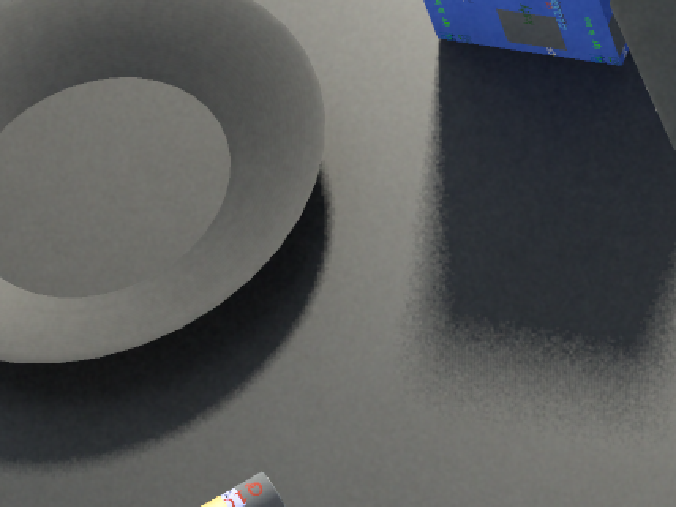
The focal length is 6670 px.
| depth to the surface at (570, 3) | 2.13 m |
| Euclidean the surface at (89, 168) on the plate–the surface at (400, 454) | 0.17 m |
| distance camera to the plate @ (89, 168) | 2.18 m |
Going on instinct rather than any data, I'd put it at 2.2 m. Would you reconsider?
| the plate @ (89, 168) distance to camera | 2.18 m |
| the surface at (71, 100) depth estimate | 2.2 m |
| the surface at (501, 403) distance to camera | 2.08 m |
